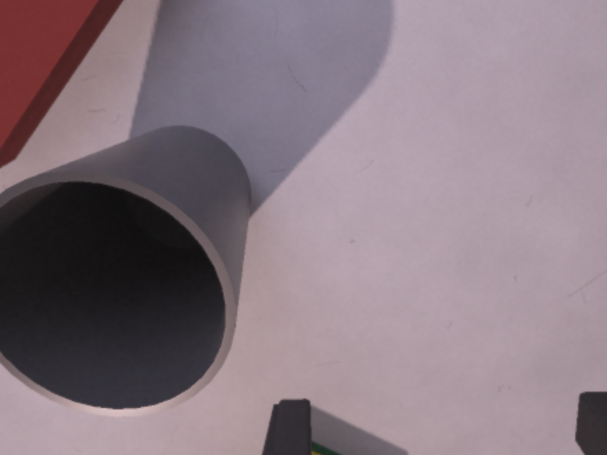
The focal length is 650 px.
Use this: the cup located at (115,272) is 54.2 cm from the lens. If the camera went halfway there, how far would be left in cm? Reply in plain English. It works out to 27.1 cm.
